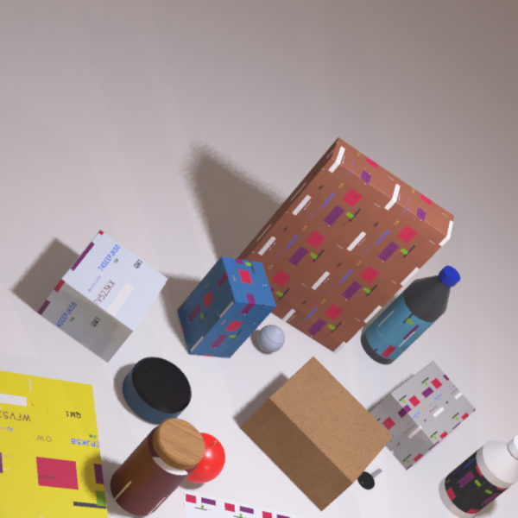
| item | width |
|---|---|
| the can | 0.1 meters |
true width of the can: 0.1 meters
